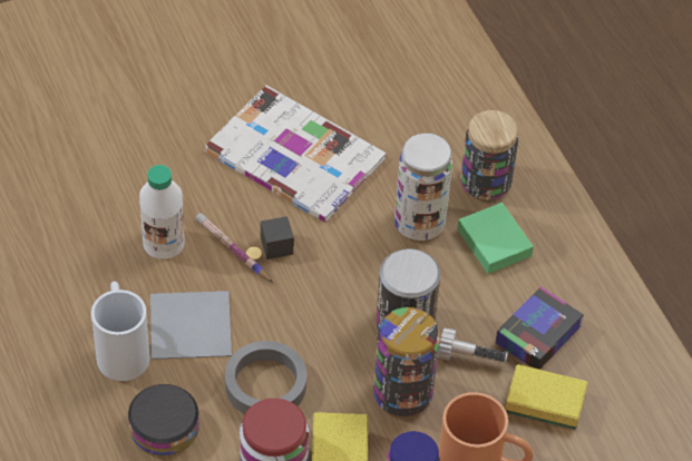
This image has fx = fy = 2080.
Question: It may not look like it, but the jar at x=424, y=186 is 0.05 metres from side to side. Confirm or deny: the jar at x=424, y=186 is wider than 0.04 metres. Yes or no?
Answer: Yes.

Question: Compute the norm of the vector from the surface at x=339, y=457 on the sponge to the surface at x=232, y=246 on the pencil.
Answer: A string stretched from the surface at x=339, y=457 on the sponge to the surface at x=232, y=246 on the pencil would measure 0.29 metres.

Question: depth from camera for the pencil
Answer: Seen from the camera, the pencil lies at a depth of 2.13 metres.

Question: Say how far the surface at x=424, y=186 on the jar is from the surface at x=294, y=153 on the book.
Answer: The surface at x=424, y=186 on the jar and the surface at x=294, y=153 on the book are 0.19 metres apart.

